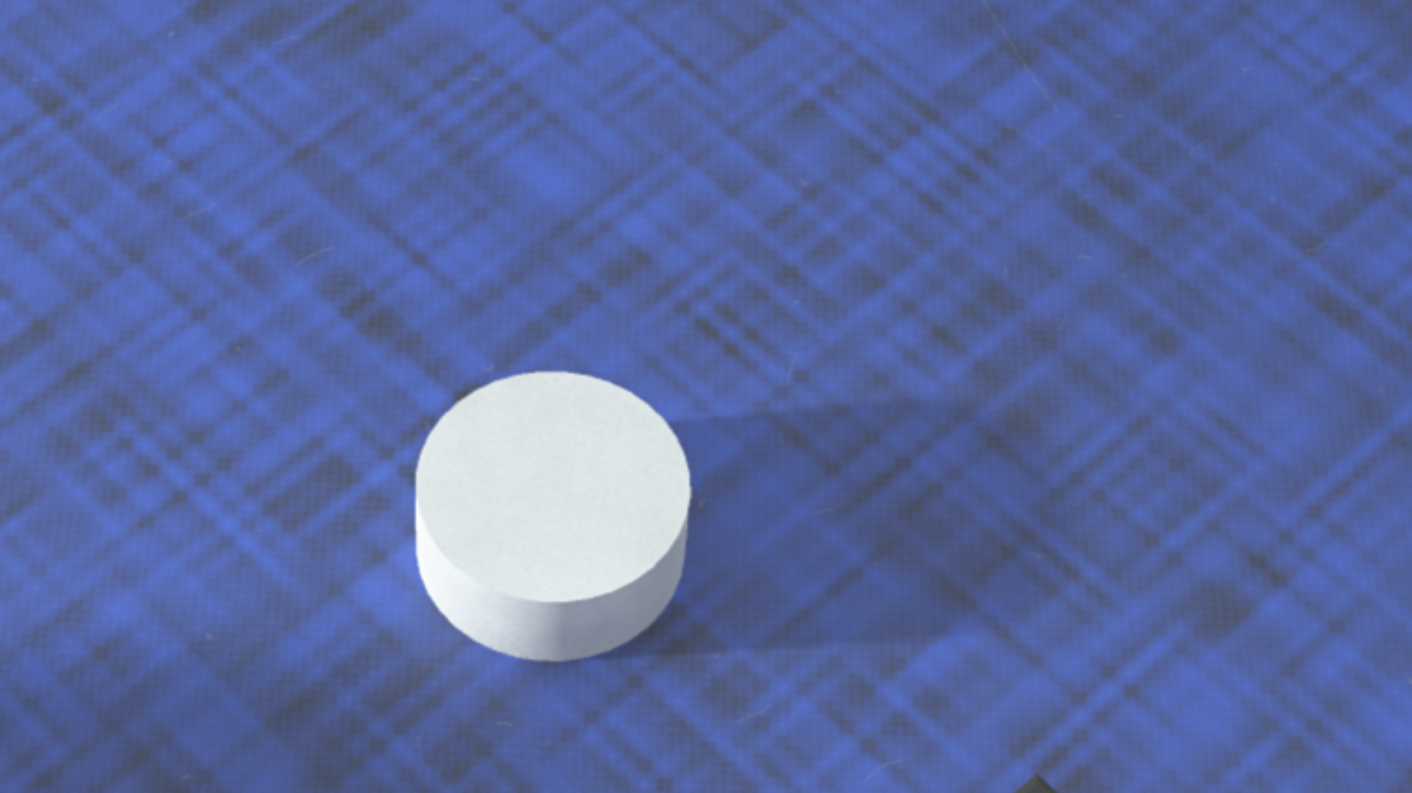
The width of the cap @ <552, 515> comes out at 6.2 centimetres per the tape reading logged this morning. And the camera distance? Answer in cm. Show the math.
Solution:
Physical size = 6.2 cm (your figure)
Opposite edges: (417, 516), (686, 516)
Size in pixels = 686 - 417 = 269 px
Focal length ~ 3690 px
Distance from the camera = focal length * physical size / size in pixels = 3690 * 6.2 / 269 = 85.0 cm
